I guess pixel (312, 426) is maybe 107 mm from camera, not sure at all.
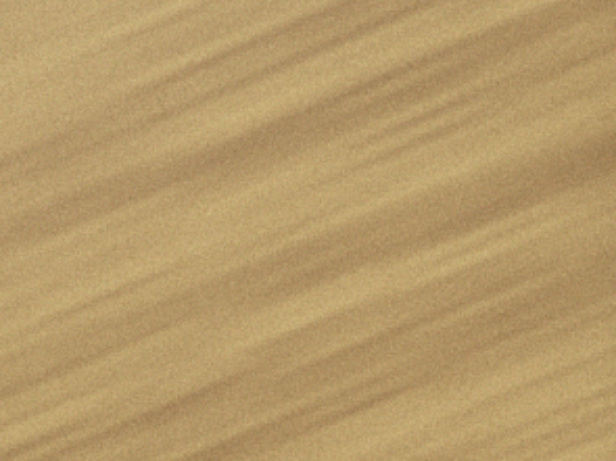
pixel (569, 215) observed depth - 103 mm
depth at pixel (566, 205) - 102 mm
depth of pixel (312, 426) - 106 mm
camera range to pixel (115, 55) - 101 mm
